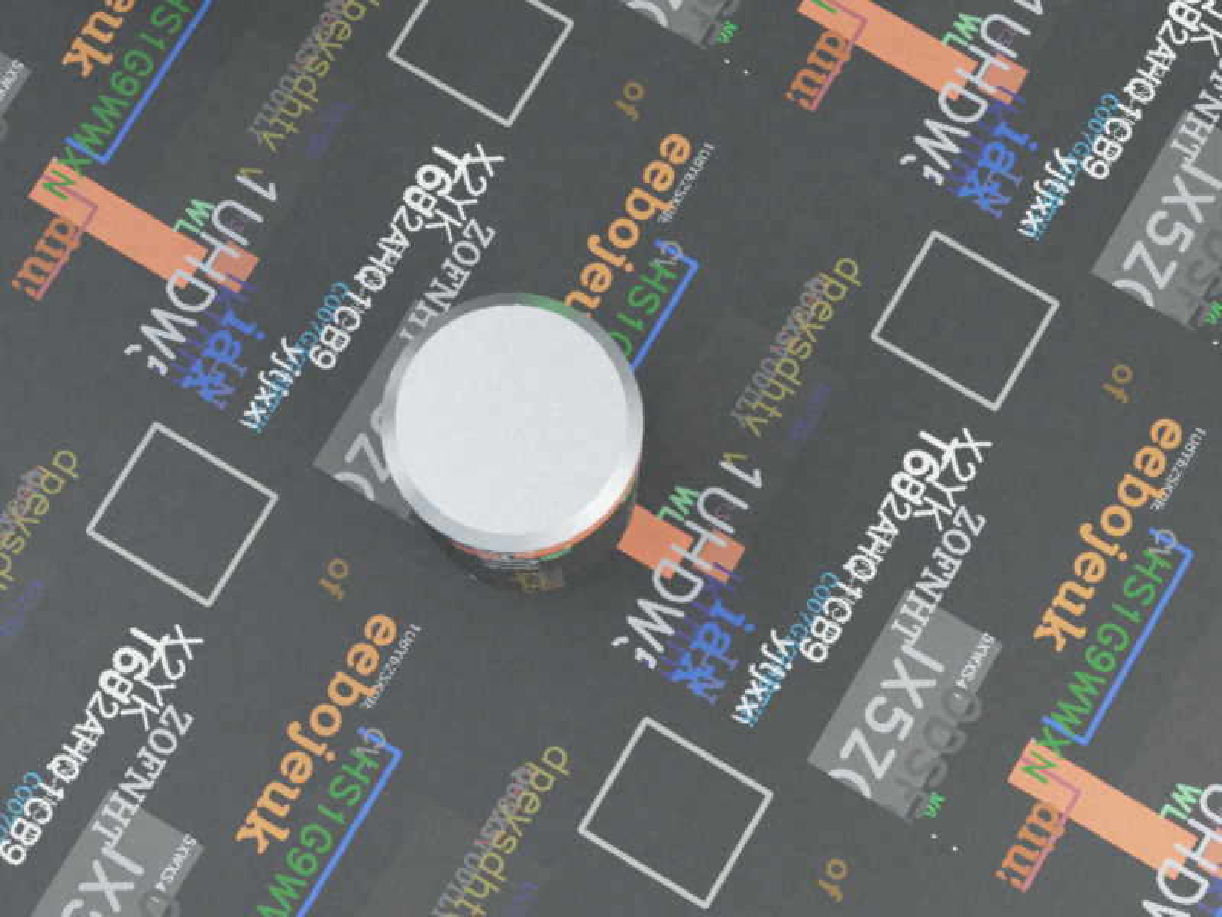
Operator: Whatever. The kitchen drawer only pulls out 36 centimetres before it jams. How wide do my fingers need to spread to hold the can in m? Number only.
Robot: 0.065
